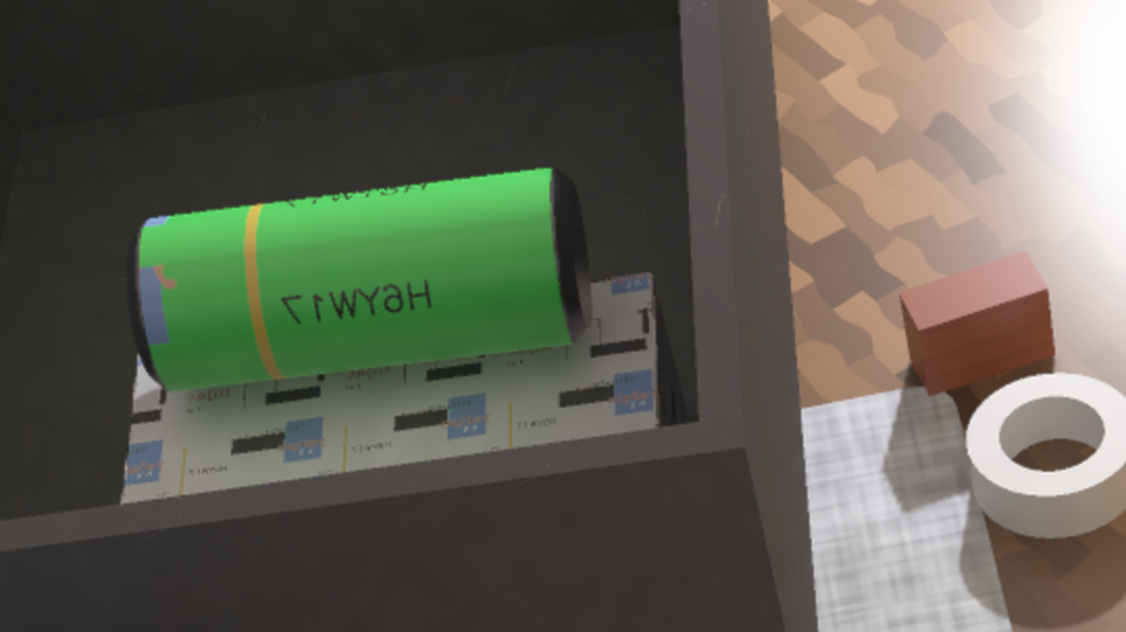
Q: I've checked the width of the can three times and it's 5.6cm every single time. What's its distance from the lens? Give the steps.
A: Real span = 5.6 cm (as stated)
Edge pixels: (347, 193), (369, 367)
Span in the image = sqrt((369 - 347)**2 + (367 - 193)**2) = 175 px
Focal length ~ 3070 px
Distance from the camera = focal length * real span / span in the image = 3070 * 5.6 / 175 = 98.2 cm
